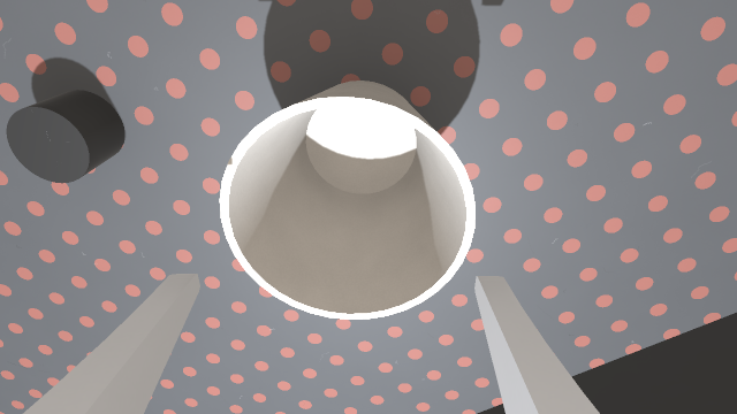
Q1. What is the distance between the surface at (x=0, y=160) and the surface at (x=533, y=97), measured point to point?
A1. 27.5 centimetres

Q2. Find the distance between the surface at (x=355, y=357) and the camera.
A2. 29 centimetres

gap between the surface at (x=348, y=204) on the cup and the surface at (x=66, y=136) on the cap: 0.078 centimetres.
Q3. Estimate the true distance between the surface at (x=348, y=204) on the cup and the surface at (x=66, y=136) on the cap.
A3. 0.078 centimetres can't be right. It looks like about 12.9 centimetres.

